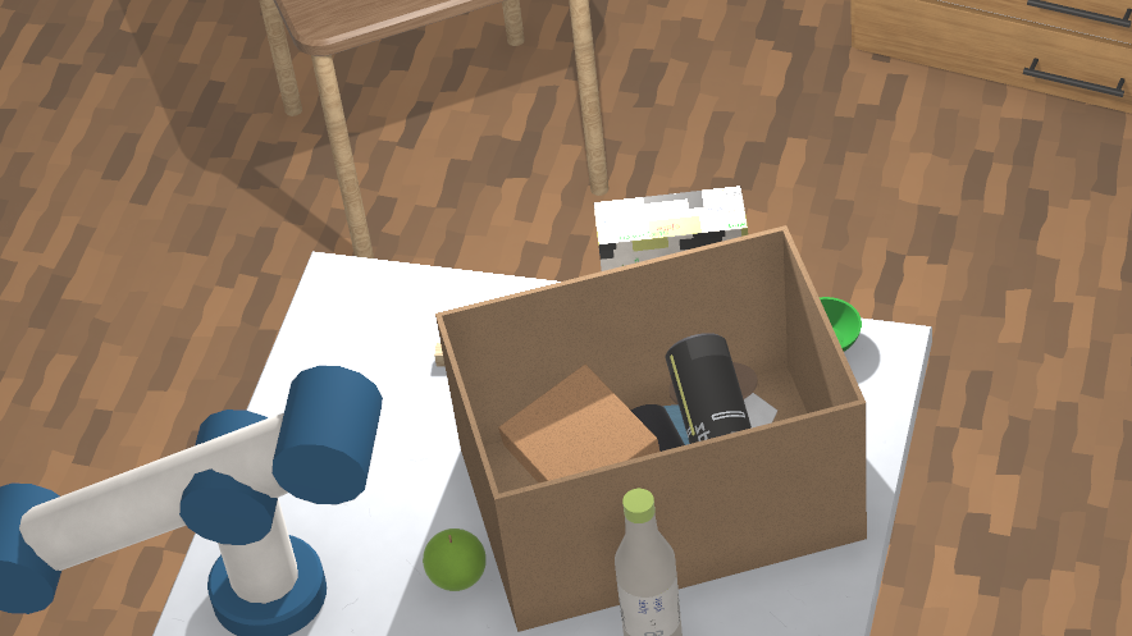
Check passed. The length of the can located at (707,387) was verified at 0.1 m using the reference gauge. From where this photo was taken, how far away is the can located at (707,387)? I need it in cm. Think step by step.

Real span = 10.0 cm (given)
Endpoints: (692, 335), (720, 435)
Span in pixels = √((720 - 692)² + (435 - 335)²) = 104 px
Focal length ≈ 2640 px
Depth = focal length · real span / span in pixels = 2640 · 10.0 / 104 = 253.8 cm
